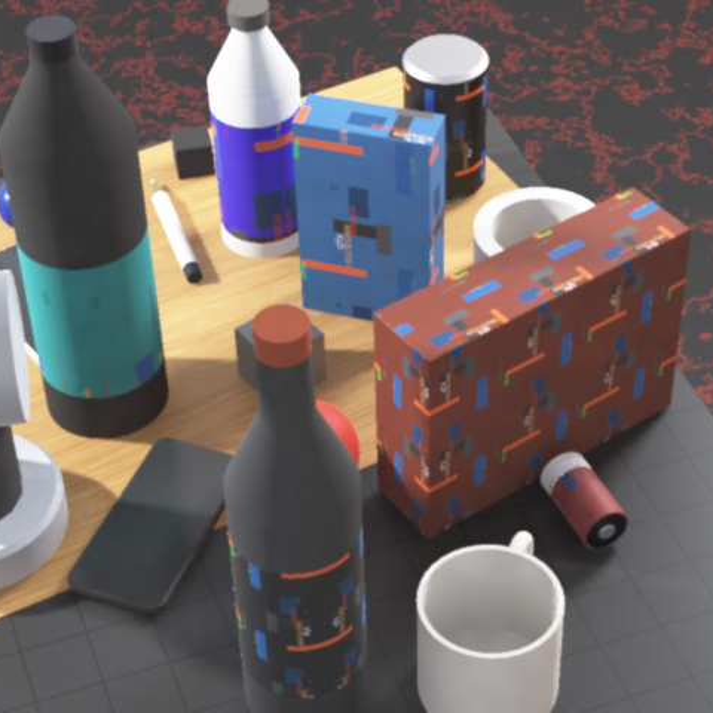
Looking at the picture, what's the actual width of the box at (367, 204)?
0.11 metres
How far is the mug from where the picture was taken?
1.2 metres
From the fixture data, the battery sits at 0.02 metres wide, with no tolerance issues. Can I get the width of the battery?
0.02 metres
